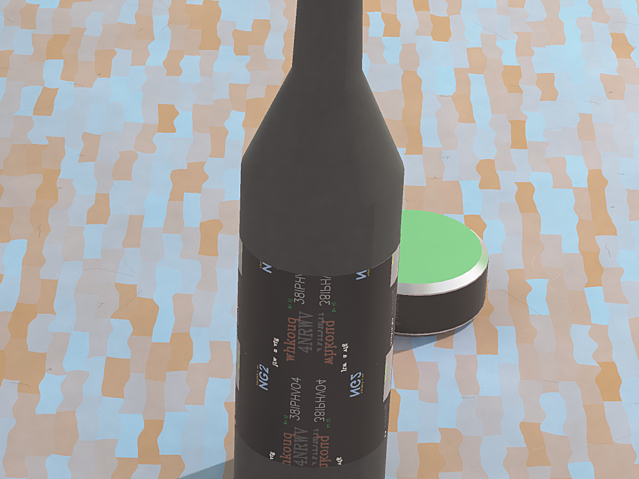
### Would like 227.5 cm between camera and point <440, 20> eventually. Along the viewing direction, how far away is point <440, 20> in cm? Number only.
169.8

